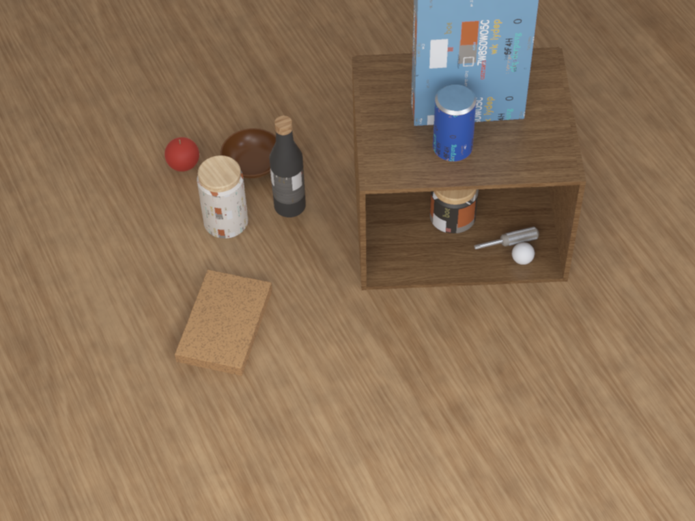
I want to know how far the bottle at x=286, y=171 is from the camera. around 2.54 m
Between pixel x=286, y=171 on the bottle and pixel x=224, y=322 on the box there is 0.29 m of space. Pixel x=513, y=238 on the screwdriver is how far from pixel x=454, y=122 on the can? around 0.37 m
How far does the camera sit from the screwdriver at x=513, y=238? around 2.54 m
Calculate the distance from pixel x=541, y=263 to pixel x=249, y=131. around 0.61 m
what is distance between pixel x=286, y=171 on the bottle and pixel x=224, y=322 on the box 0.29 m
